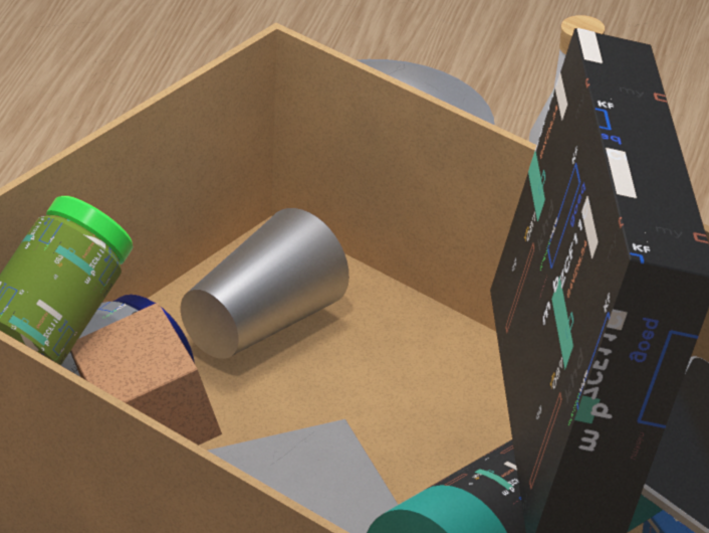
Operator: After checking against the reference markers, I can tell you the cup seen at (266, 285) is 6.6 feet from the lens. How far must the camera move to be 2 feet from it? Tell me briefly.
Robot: That would be 4.6 feet.
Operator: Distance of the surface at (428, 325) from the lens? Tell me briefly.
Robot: Depth: 6.8 feet.
